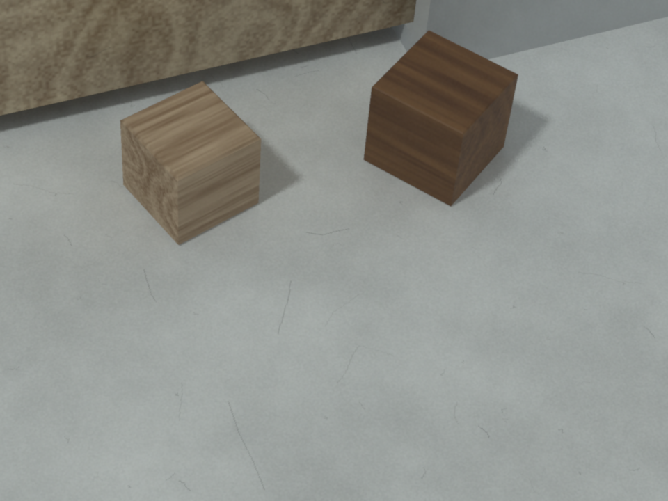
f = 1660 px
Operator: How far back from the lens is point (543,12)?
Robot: 552 millimetres
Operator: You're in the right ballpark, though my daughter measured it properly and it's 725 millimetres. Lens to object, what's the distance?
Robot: 725 millimetres
